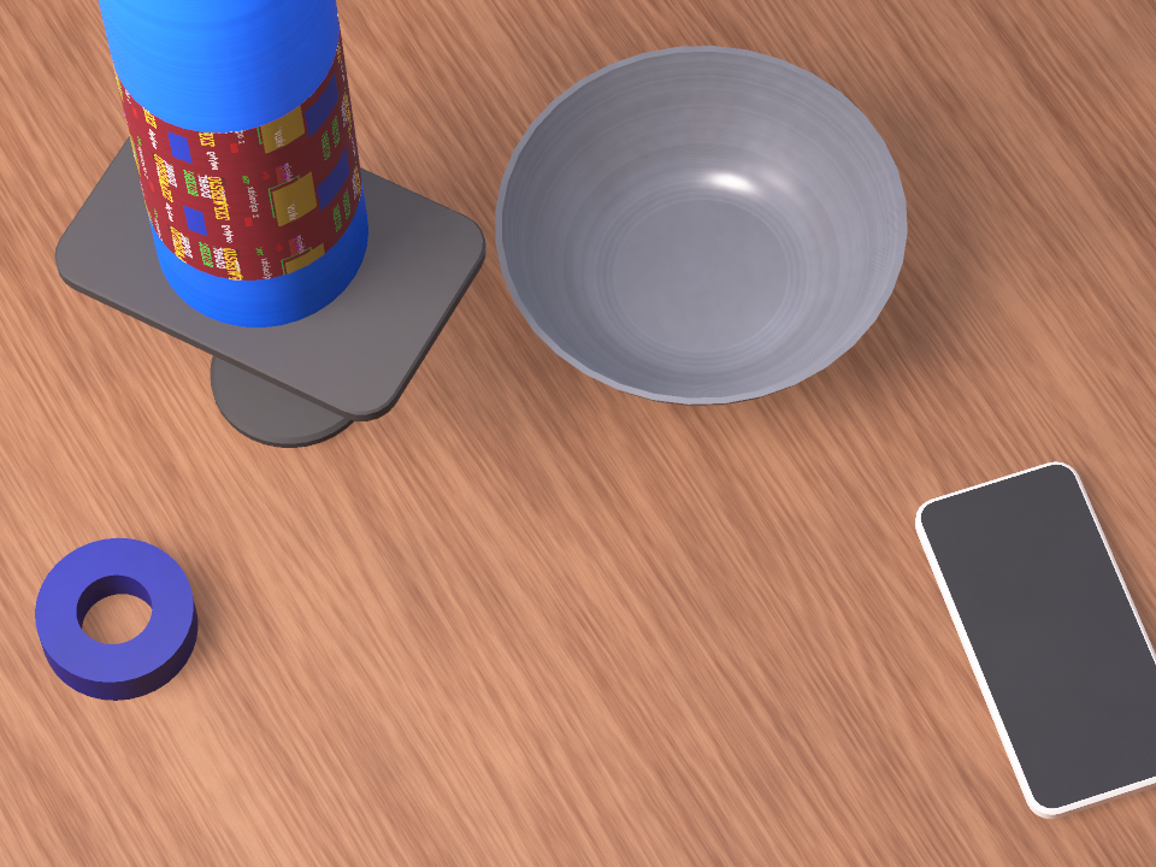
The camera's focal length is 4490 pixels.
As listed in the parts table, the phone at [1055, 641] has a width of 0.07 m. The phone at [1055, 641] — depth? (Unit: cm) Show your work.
True span ≈ 7.0 cm (your figure)
Opposite edges: (975, 672), (1134, 607)
Apparent span = √((1134 − 975)² + (672 − 607)²) = 172 px
Distance from the camera = focal length × true span ÷ apparent span = 4490 × 7.0 ÷ 172 = 182.7 cm
